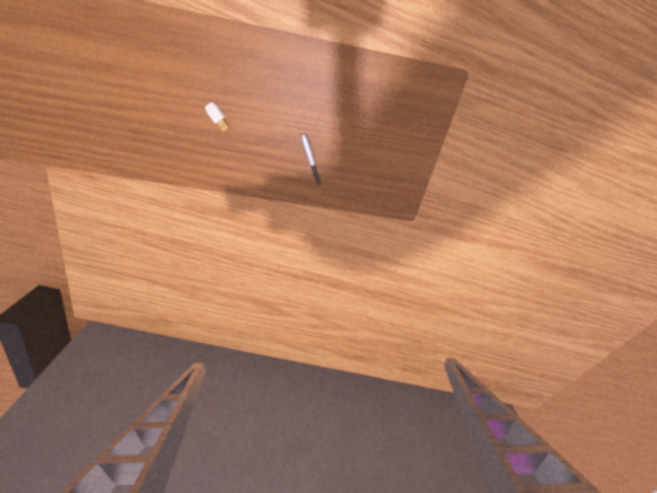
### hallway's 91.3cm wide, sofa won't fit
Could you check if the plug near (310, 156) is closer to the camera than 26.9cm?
no

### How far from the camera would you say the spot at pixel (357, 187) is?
40.7cm

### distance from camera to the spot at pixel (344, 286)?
50.5cm

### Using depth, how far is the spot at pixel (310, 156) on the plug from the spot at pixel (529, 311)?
50.5cm

